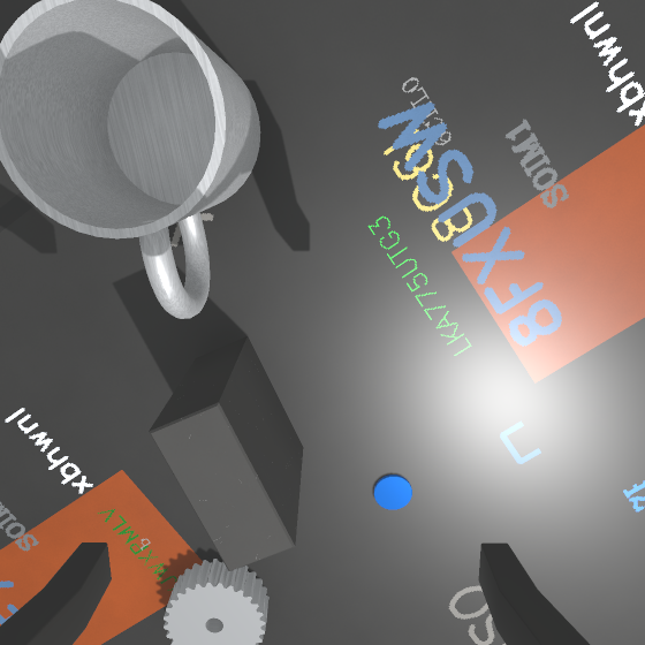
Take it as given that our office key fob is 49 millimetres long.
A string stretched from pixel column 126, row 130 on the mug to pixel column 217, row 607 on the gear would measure 240 millimetres.
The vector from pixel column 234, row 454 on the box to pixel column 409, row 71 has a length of 175 millimetres.
